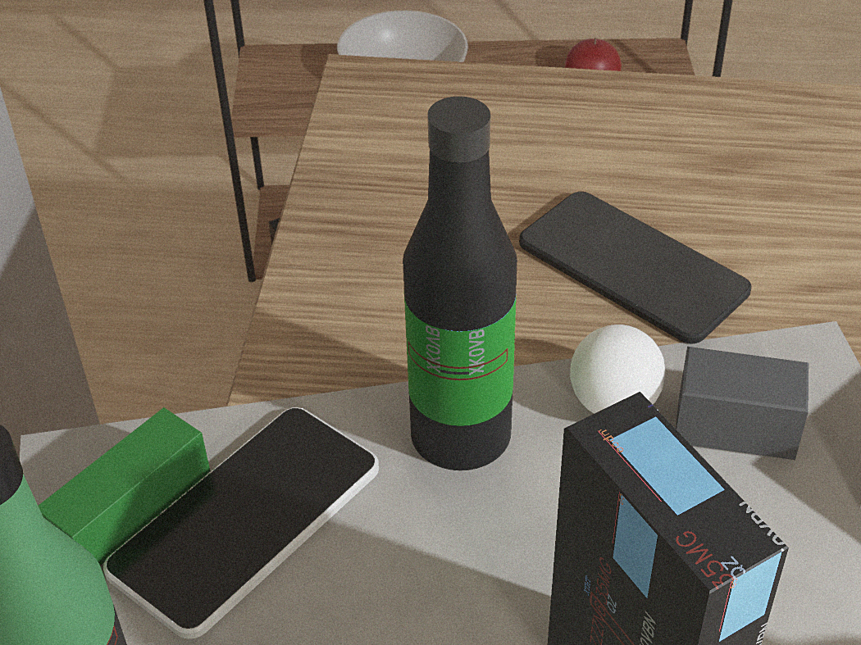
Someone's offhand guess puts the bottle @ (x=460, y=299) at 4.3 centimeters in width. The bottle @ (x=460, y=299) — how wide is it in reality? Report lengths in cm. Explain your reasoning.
Depth: about 69.3 cm
Edge pixels: (403, 283), (516, 283)
Size in pixels = 516 - 403 = 113 px
Focal length: about 1340 px
Actual size = depth * size in pixels / focal length = 69.3 * 113 / 1340 = 5.8 cm
